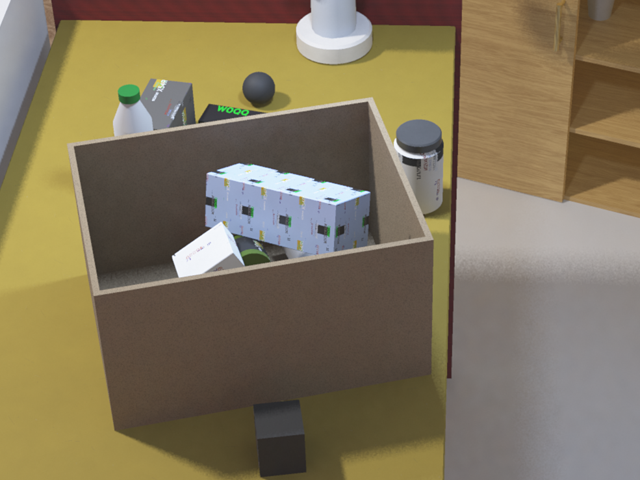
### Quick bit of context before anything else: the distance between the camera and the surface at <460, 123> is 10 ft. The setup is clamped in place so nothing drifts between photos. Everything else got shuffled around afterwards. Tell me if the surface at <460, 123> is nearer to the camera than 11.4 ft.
yes

